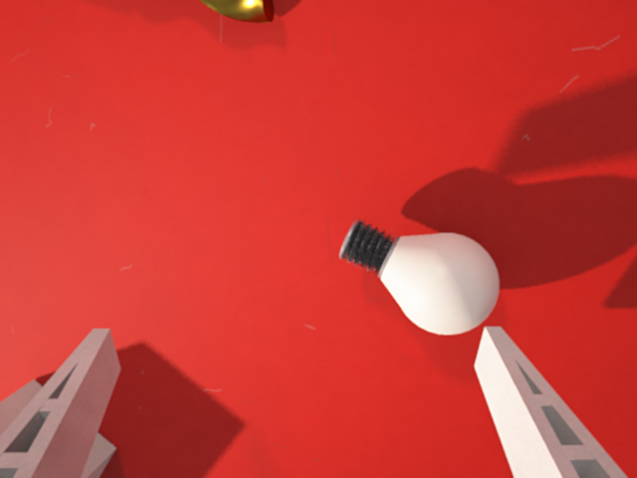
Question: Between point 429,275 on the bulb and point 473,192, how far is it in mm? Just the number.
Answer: 28

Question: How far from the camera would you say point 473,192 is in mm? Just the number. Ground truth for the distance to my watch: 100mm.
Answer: 127

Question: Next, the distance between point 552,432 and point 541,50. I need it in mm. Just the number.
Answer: 81

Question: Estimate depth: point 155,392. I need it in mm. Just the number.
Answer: 192

